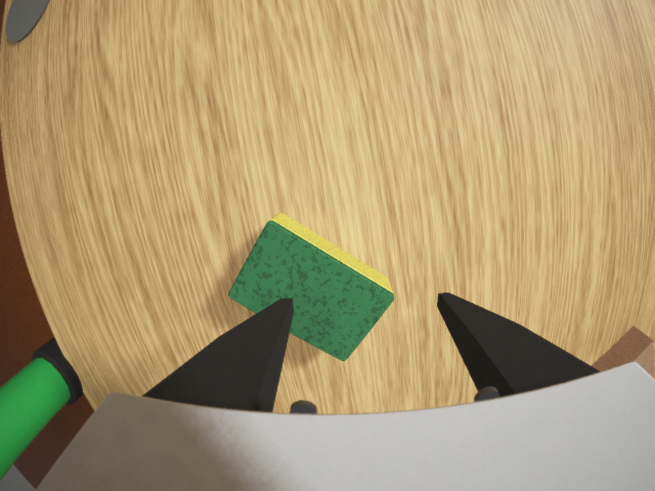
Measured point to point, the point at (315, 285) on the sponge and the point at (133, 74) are 23.5 centimetres apart.
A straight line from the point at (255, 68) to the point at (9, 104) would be 32.3 centimetres long.
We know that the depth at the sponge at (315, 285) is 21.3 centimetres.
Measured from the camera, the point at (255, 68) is 21 centimetres away.
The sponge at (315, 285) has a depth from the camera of 21.3 centimetres.
